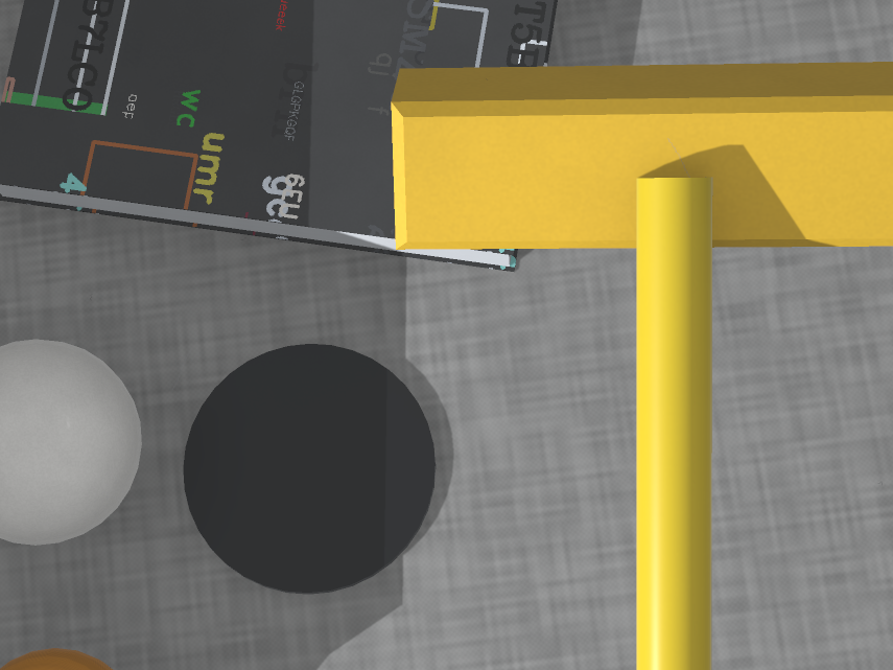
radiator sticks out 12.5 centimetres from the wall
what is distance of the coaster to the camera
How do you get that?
Actual span: about 9.2 cm
Endpoints: (220, 558), (398, 380)
Span in pixels = sqrt((398 - 220)^2 + (558 - 380)^2) = 252 px
Focal length: about 2110 px
Depth = focal length * actual span / span in pixels = 2110 * 9.2 / 252 = 77.0 cm
